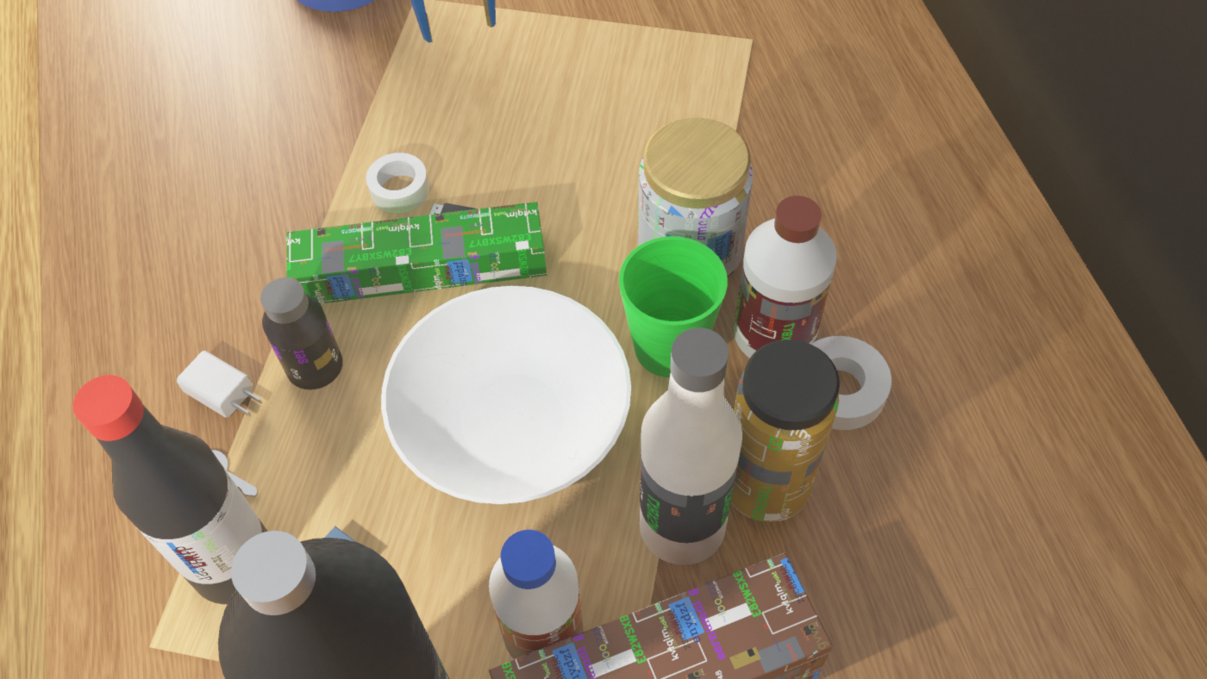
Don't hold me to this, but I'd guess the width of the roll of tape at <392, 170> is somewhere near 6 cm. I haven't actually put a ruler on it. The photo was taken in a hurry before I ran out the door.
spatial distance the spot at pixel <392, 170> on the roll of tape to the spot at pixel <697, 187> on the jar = 29 cm
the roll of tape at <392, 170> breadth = 5 cm
